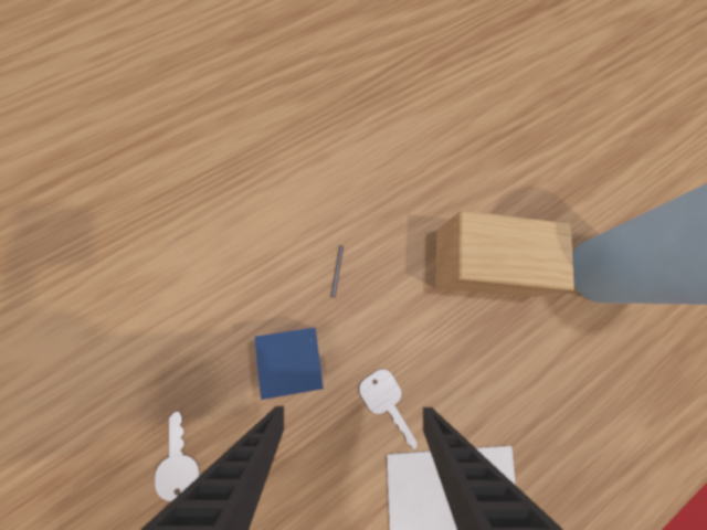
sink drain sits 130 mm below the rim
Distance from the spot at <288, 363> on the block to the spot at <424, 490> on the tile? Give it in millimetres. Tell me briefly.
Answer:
approx 126 mm
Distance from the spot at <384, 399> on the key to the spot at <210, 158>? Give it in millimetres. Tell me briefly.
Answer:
About 210 mm.
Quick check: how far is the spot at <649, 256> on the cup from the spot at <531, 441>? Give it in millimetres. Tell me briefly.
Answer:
Close to 142 mm.
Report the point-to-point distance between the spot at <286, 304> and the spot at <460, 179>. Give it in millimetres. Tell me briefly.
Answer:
About 164 mm.
